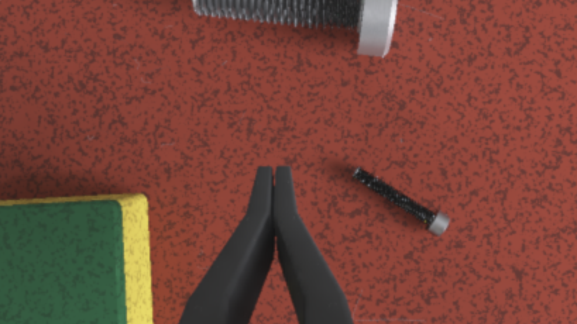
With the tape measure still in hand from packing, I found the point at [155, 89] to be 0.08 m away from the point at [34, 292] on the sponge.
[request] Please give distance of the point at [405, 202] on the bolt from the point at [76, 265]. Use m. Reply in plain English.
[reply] It comes to 0.11 m.
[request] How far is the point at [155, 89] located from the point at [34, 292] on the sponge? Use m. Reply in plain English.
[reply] Using the given value, 0.08 m.
